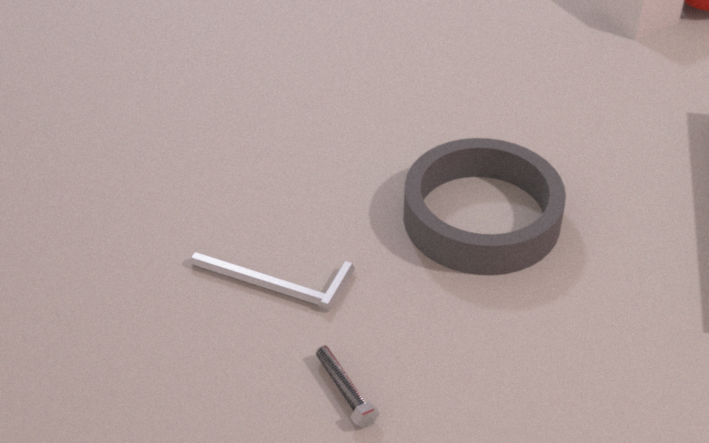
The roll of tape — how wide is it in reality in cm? About 9 cm.
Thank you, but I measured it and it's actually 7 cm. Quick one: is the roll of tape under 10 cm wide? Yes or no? Yes.
